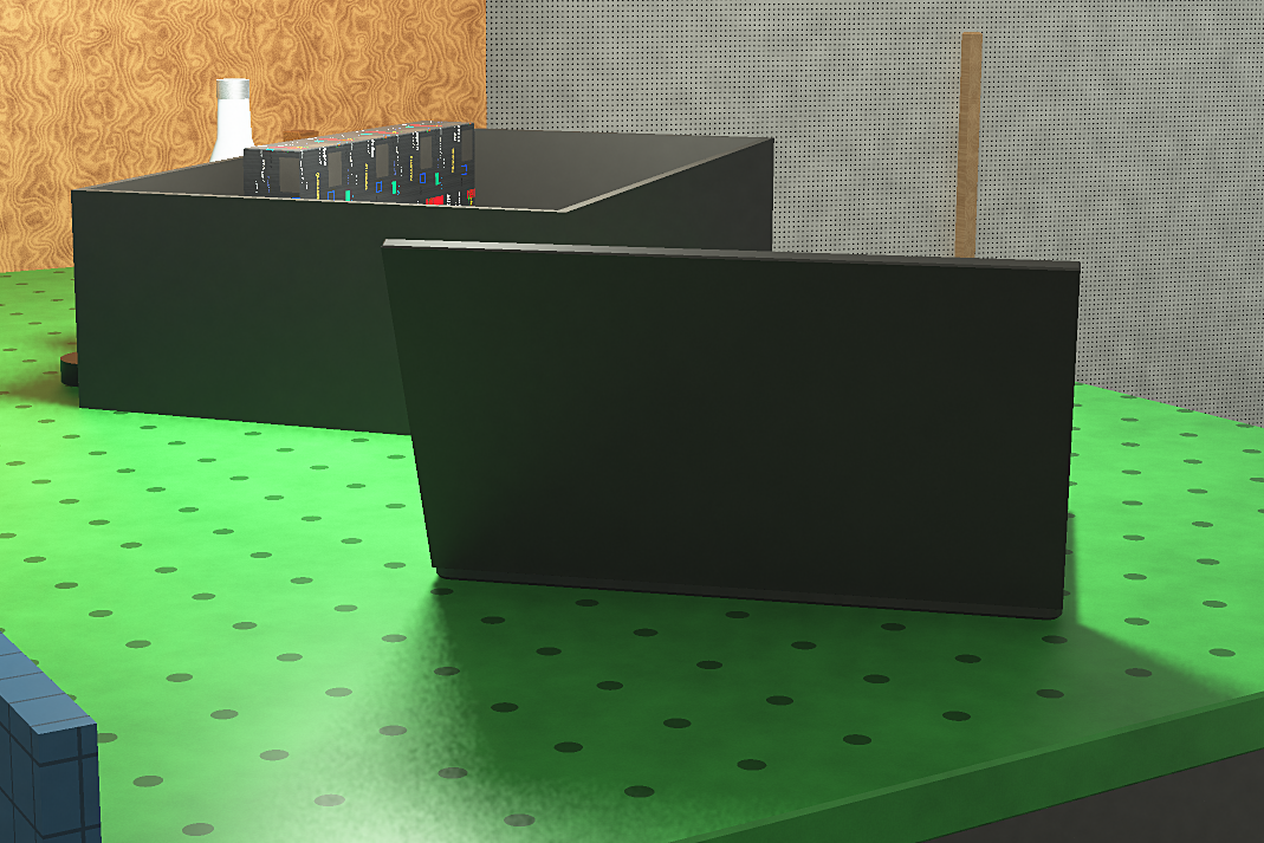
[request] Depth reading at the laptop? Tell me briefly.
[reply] Approximately 111 cm.
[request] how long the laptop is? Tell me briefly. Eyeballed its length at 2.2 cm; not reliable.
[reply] I'd put the laptop at 34.7 cm.
